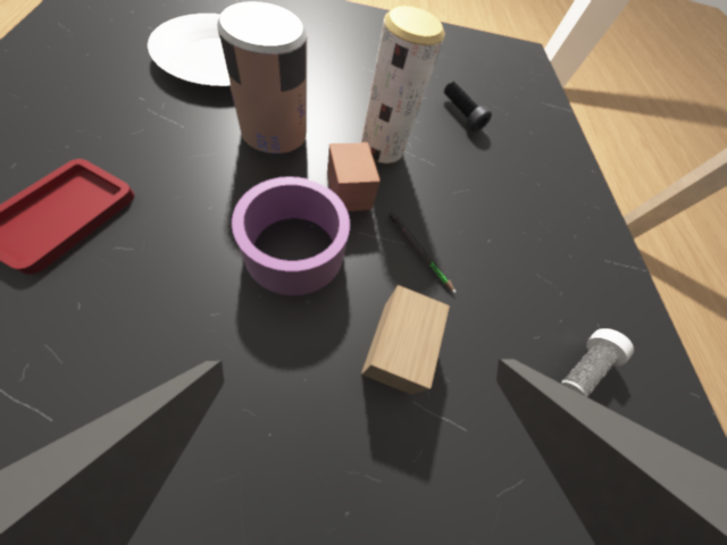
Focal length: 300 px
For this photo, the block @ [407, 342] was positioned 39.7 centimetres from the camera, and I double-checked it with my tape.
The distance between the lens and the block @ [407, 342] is 39.7 centimetres.
